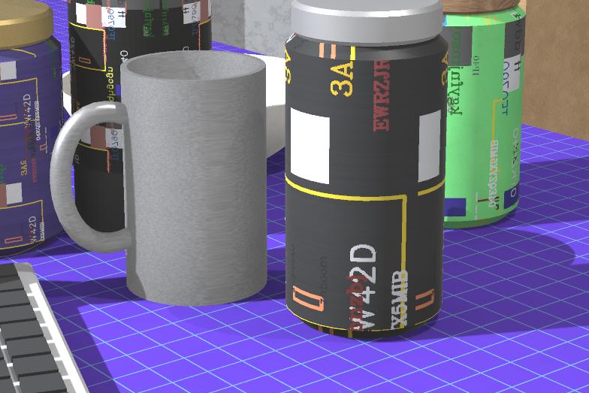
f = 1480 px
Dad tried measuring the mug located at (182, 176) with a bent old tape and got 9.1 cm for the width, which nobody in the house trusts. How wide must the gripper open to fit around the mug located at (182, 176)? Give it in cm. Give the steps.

Distance ≈ 69.7 cm
Endpoints: (49, 179), (266, 178)
Span in pixels = √((266 - 49)² + (179 - 178)²) = 217 px
Physical span = distance × span in pixels / focal length = 69.7 × 217 / 1480 = 10.2 cm
